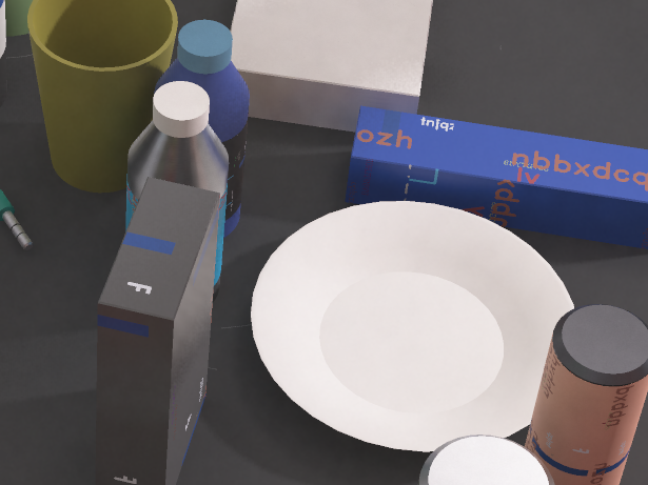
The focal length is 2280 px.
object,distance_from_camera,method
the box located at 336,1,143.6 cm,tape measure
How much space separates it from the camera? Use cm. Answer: 143.6 cm
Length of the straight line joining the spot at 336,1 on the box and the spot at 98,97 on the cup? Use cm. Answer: 21.2 cm
